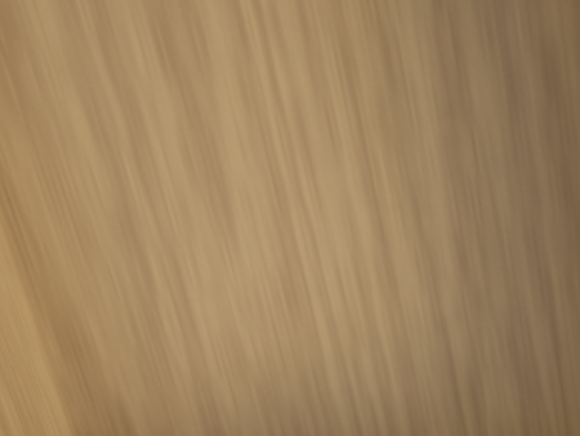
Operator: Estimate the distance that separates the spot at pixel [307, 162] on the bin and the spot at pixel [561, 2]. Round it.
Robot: approx. 9 centimetres
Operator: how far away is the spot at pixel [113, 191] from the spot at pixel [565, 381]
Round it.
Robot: approx. 17 centimetres
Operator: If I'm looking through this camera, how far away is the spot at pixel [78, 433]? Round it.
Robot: approx. 31 centimetres
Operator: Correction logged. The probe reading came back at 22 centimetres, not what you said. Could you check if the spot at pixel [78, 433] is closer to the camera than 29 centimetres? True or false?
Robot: true
